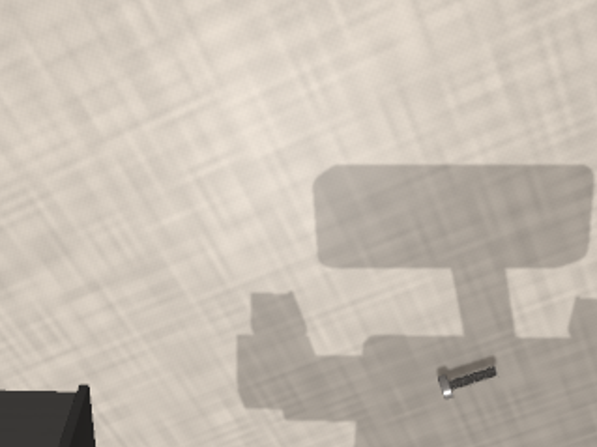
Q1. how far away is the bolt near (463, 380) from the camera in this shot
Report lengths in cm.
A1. 32.9

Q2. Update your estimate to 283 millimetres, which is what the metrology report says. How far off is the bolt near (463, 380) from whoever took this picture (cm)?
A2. 28.3

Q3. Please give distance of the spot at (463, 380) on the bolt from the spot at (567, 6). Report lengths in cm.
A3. 12

